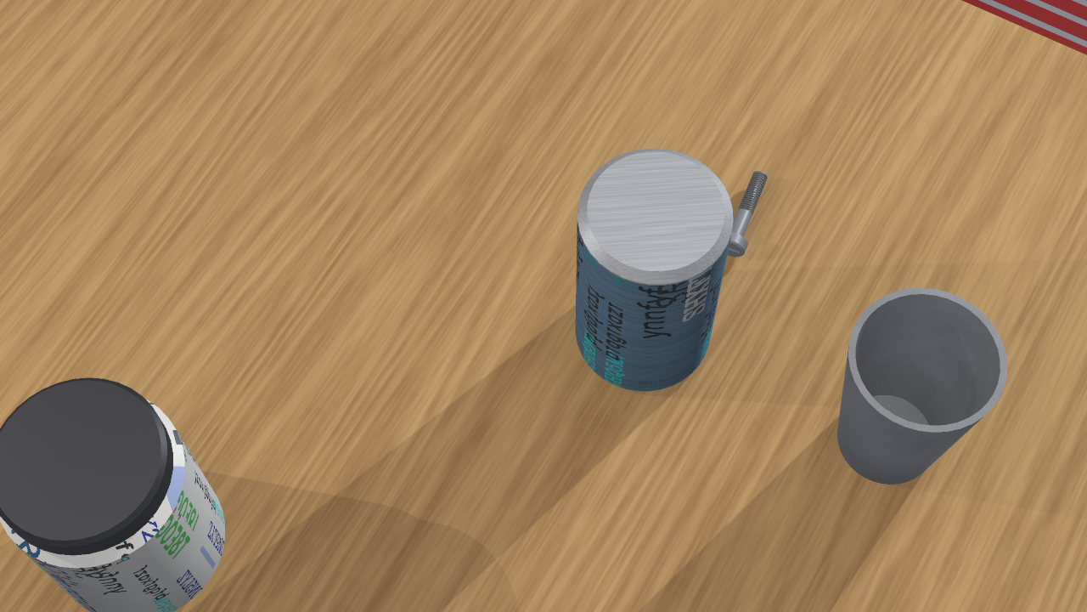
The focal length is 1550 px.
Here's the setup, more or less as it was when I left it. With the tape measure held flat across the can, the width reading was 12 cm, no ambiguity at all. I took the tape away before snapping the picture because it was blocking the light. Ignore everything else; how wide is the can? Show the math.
Actual size ~ 12.0 cm (from the question)
So the width is 12.0 cm.
